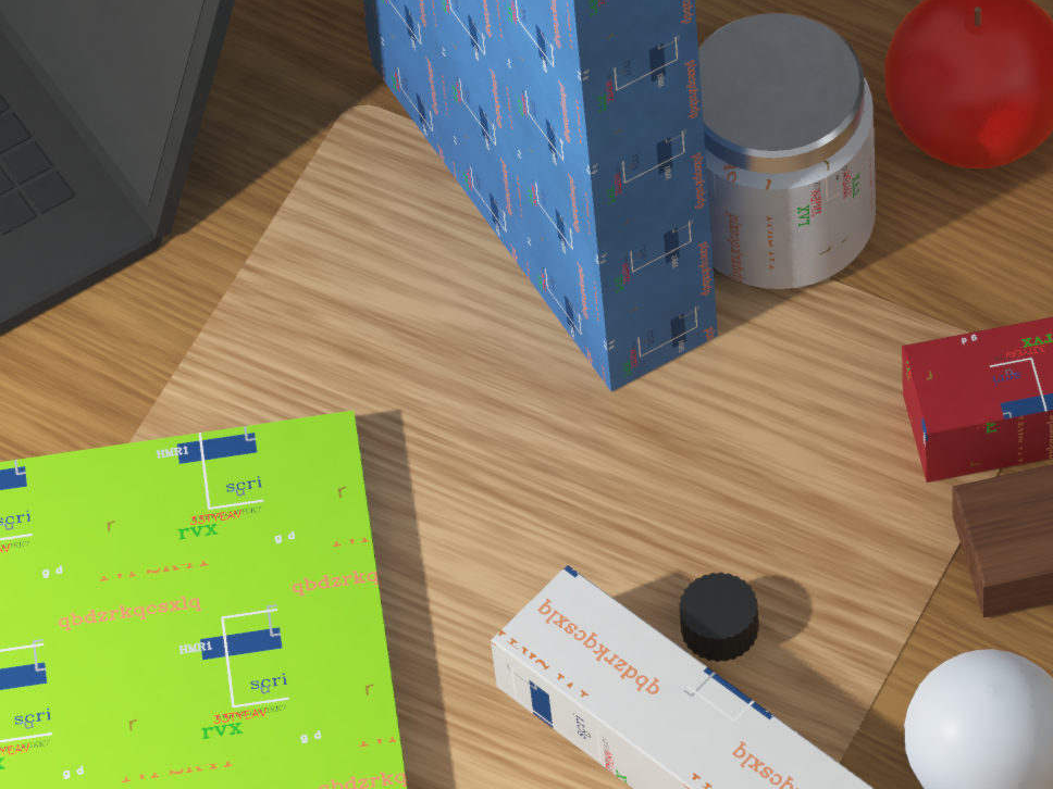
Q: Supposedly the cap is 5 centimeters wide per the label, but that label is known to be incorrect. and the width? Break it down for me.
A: Distance from the camera ≈ 238.1 cm
Edge pixels: (680, 619), (757, 615)
Apparent size = √((757 − 680)² + (619 − 615)²) = 77 px
Focal length ≈ 5880 px
Physical size = distance from the camera × apparent size / focal length = 238.1 × 77 / 5880 = 3.1 cm
